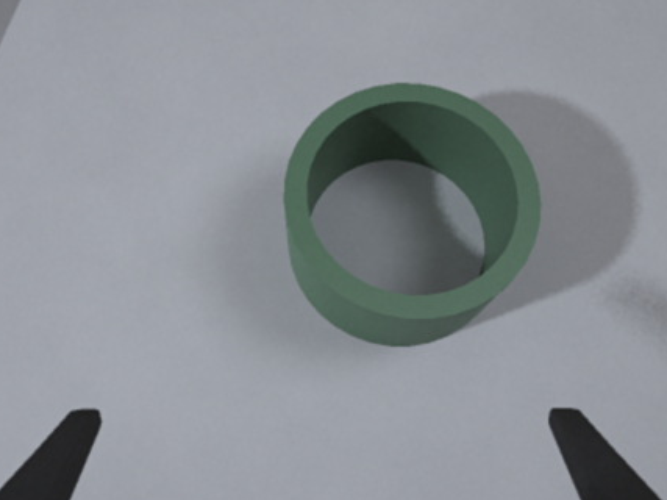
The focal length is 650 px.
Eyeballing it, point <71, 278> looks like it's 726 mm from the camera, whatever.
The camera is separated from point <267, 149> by 289 mm.
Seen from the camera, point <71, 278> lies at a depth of 266 mm.
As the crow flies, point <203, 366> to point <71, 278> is 67 mm.
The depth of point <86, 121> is 291 mm.
